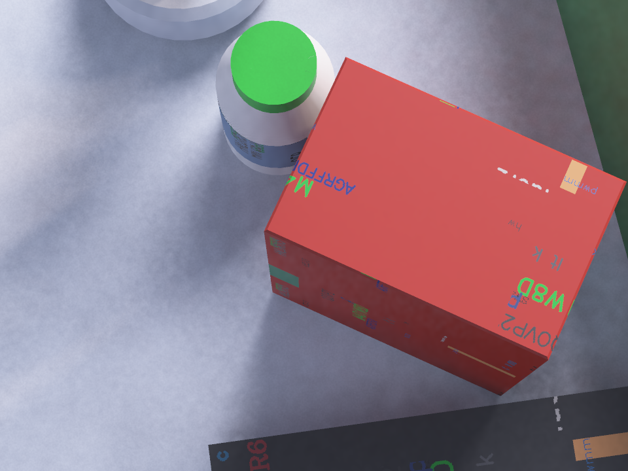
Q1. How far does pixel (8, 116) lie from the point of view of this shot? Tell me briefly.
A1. Roughly 74.7 cm from the viewpoint.

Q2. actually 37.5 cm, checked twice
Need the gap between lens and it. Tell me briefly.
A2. It's 37.5 cm away.

